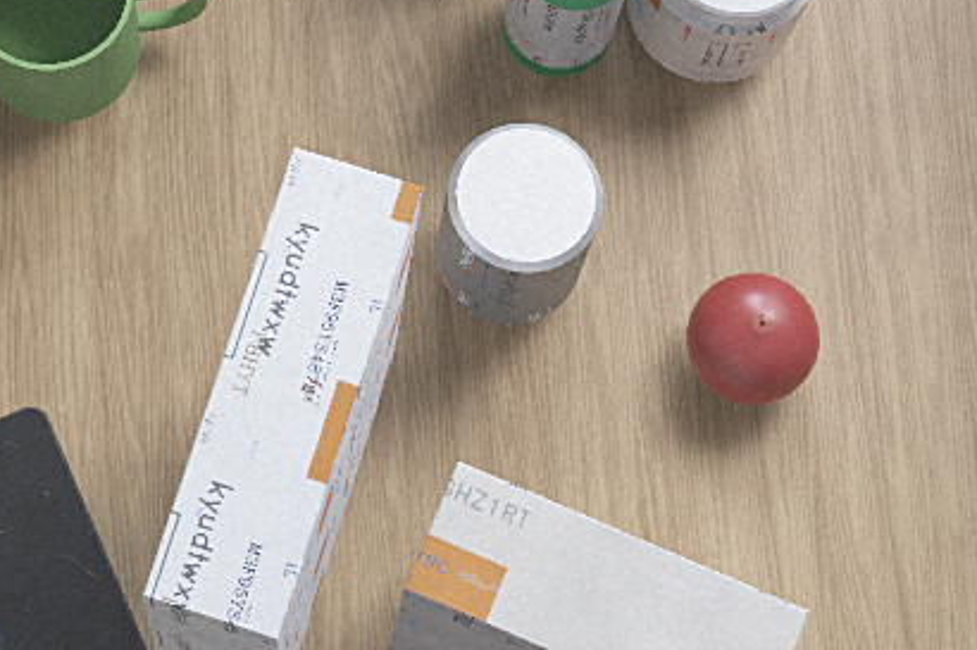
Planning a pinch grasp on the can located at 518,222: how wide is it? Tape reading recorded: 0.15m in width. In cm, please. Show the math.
True span ~ 15.0 cm (your figure)
No estimate is needed, so the answer is 15.0 cm.
